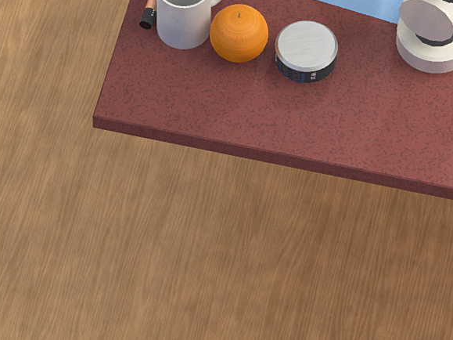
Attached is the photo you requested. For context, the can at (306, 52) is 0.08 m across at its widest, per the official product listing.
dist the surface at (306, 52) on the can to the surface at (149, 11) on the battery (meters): 0.22
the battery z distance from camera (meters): 4.04
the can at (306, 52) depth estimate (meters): 3.98
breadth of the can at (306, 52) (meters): 0.08
